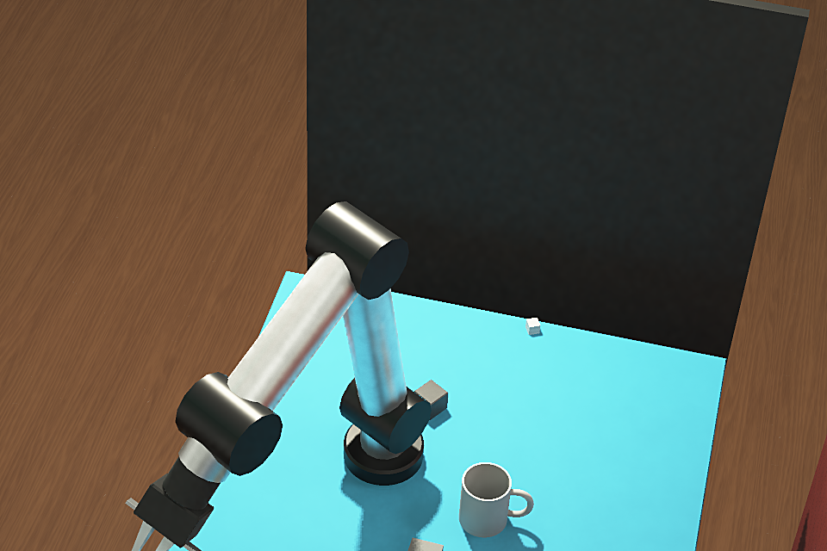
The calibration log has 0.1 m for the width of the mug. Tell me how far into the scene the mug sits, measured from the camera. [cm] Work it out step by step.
Actual span = 10.0 cm, as given
Opposite edges: (462, 525), (510, 479)
Span in the image = √((510 − 462)² + (525 − 479)²) = 66 px
Focal length ≈ 1810 px
Distance = focal length × actual span / span in the image = 1810 × 10.0 / 66 = 274.2 cm
